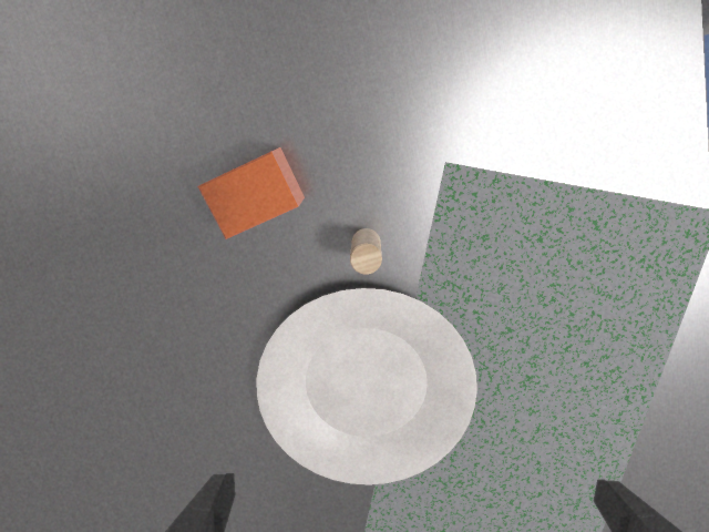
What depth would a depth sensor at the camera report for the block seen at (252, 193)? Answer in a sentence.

Its depth is about 37.7 cm.

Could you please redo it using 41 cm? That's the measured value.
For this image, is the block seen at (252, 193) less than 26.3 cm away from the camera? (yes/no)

No.

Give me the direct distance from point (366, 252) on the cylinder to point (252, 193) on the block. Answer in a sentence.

I get 9.9 cm.

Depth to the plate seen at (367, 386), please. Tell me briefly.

50.1 cm from the camera.

